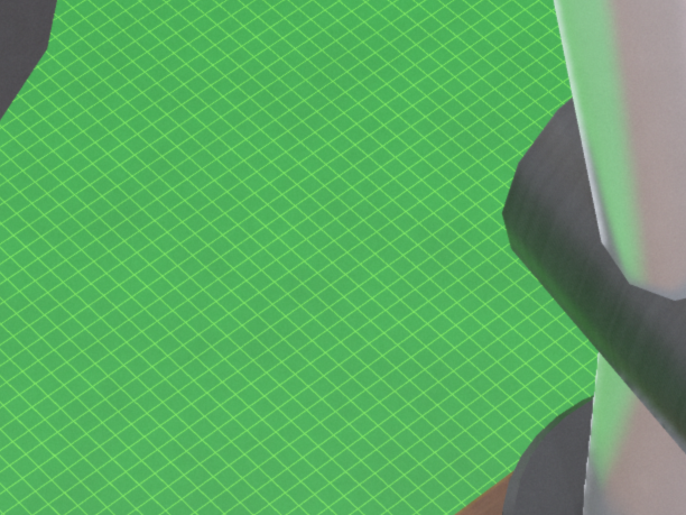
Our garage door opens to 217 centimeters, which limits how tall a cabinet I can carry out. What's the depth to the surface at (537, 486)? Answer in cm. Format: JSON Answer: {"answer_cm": 125.8}
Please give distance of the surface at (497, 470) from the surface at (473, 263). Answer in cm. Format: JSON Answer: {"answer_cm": 15.5}
